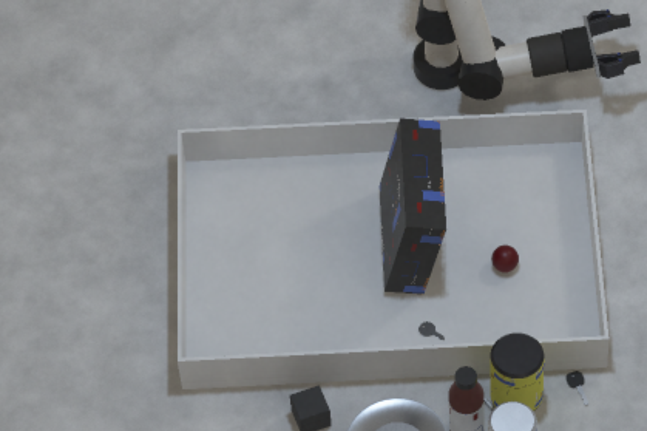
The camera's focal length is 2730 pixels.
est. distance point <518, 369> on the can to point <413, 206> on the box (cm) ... 28
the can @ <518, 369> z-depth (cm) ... 373
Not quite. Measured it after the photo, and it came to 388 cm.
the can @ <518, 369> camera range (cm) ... 388
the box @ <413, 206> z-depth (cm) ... 395
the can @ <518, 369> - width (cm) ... 7
